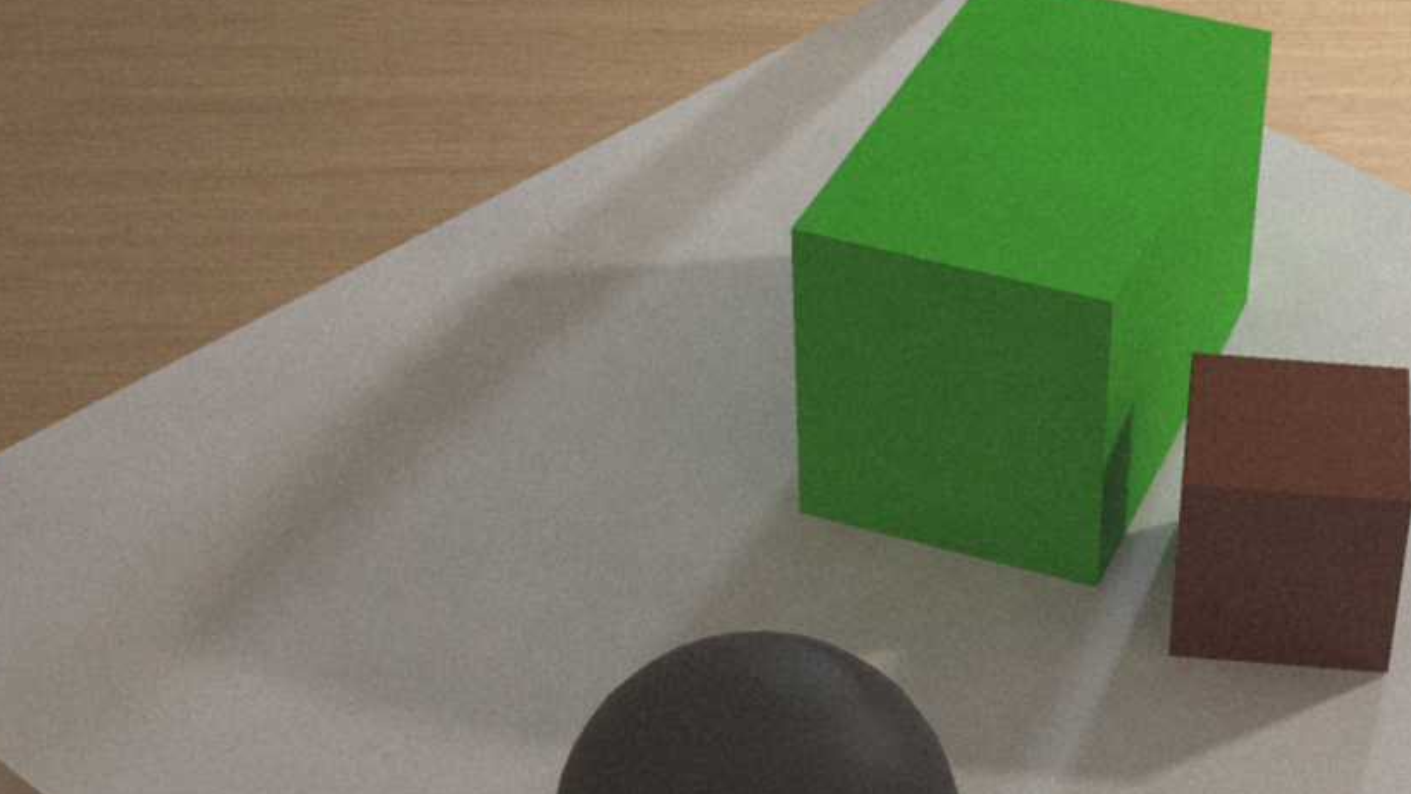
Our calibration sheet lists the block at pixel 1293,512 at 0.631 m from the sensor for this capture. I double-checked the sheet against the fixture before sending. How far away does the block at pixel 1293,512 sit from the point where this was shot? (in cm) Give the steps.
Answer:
Depth = 63.1 cm (from the question)
So the depth is 63.1 cm.
